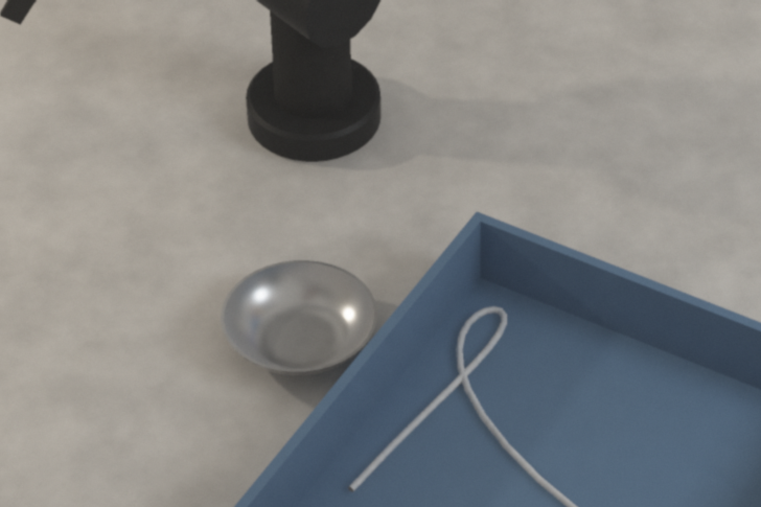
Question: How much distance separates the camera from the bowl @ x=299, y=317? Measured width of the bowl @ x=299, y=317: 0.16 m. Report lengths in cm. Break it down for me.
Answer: True size = 16.0 cm (your figure)
Endpoints: (221, 317), (376, 317)
Size in pixels = 376 − 221 = 155 px
Focal length ≈ 3170 px
Distance = focal length × true size ÷ size in pixels = 3170 × 16.0 ÷ 155 = 327.2 cm
